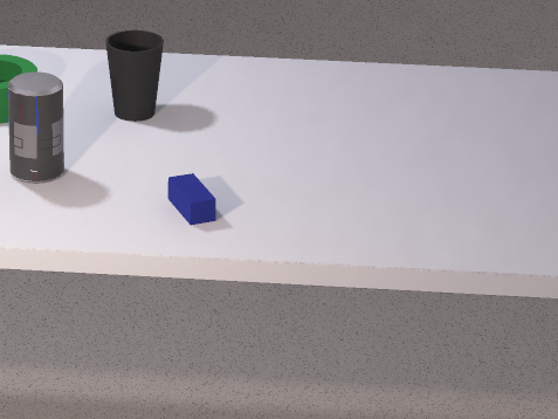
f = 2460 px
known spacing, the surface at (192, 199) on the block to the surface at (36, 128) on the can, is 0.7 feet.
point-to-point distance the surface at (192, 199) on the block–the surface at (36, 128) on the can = 0.7 feet
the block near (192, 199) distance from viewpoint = 9.4 feet
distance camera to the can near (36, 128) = 9.6 feet
